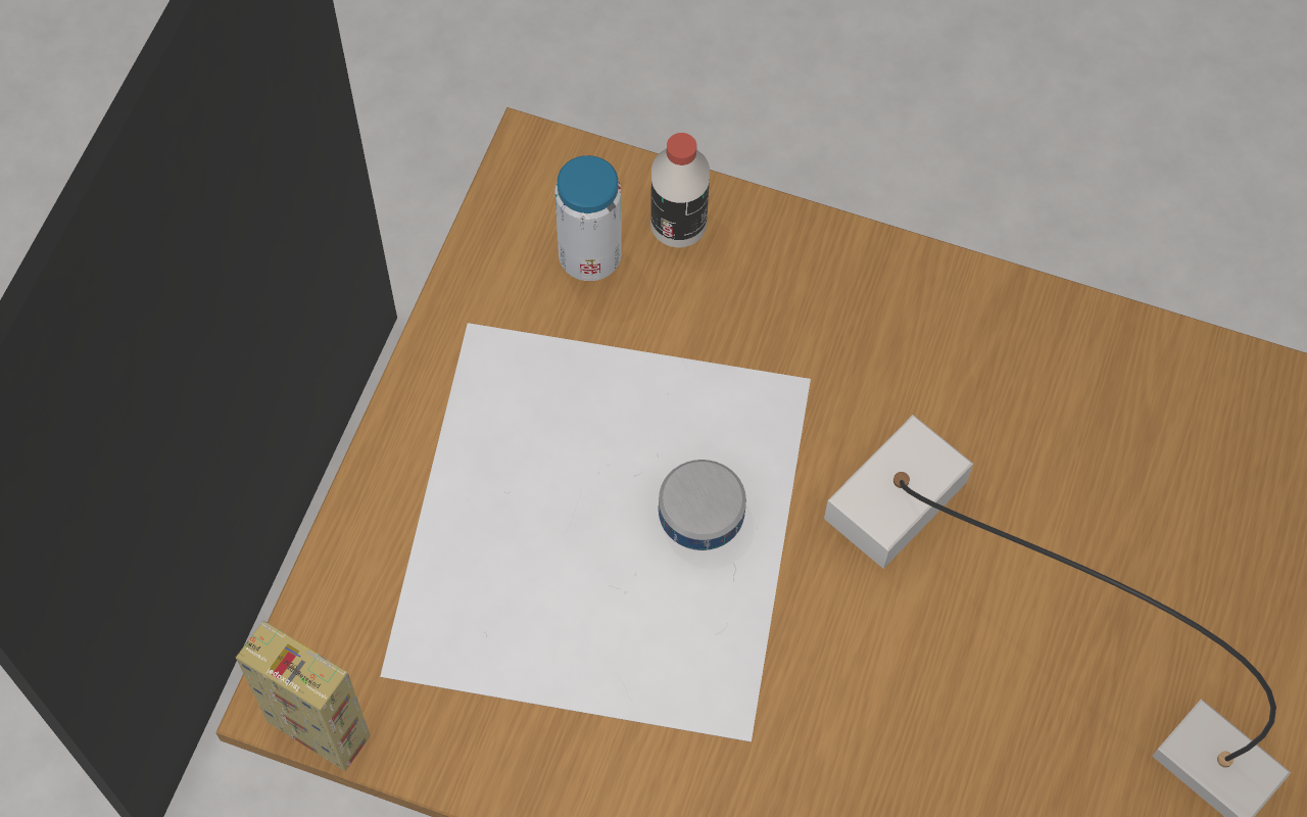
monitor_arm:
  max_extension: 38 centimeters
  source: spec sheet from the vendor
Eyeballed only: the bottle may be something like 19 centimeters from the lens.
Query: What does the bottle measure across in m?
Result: Around 0.06m.
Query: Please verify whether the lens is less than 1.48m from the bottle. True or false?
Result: False.
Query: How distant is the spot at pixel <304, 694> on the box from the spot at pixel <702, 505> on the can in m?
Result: Around 0.45m.
